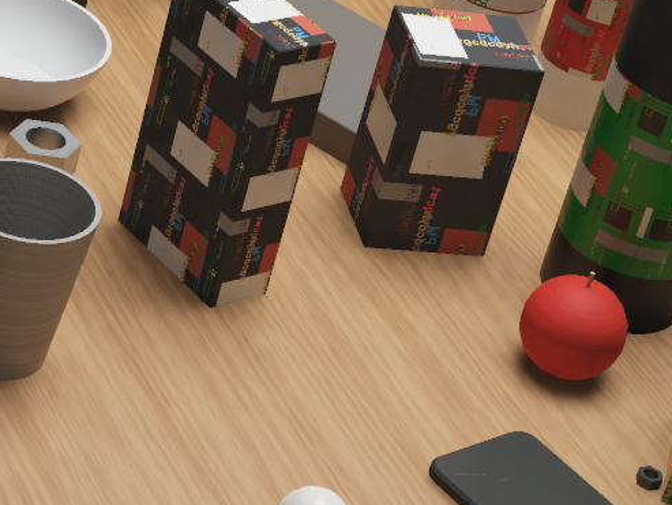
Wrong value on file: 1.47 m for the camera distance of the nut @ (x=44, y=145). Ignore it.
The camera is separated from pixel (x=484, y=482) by 1.44 m.
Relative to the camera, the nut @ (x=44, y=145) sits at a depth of 1.62 m.
